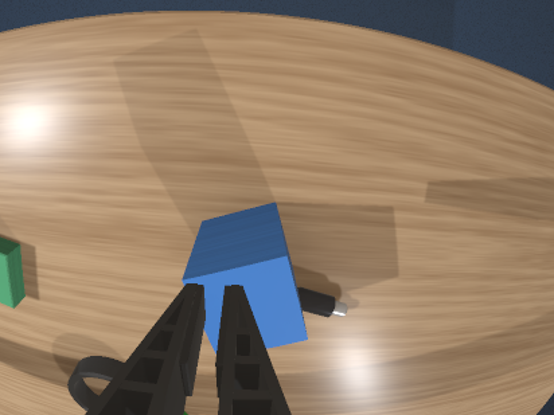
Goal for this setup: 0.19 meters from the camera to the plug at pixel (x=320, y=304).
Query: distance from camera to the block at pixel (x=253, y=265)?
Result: Along the camera's viewing axis, the block at pixel (x=253, y=265) is 0.159 meters out.
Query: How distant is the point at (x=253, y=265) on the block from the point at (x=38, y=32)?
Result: From the point at (x=253, y=265) on the block to the point at (x=38, y=32) it is 0.223 meters.
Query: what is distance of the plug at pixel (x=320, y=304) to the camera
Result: The plug at pixel (x=320, y=304) has a depth from the camera of 0.245 meters.
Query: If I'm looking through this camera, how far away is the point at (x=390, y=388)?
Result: The point at (x=390, y=388) is at a depth of 0.317 meters.
